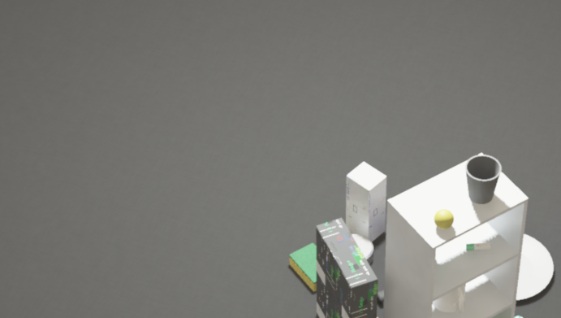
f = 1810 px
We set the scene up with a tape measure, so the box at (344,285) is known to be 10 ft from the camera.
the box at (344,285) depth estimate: 10 ft
